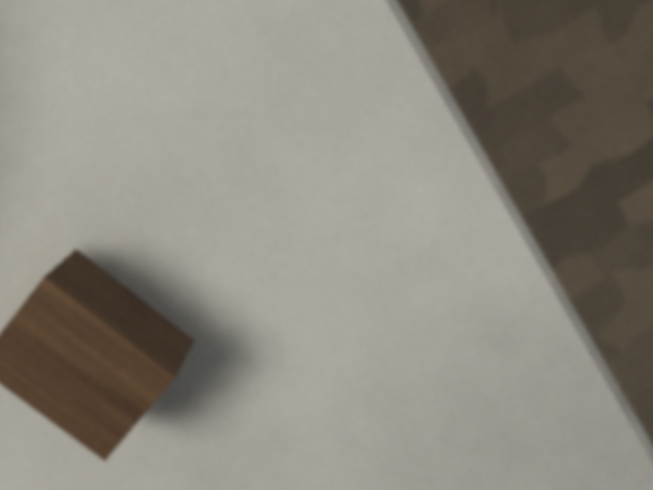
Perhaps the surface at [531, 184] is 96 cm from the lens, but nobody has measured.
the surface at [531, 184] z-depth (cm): 116.5
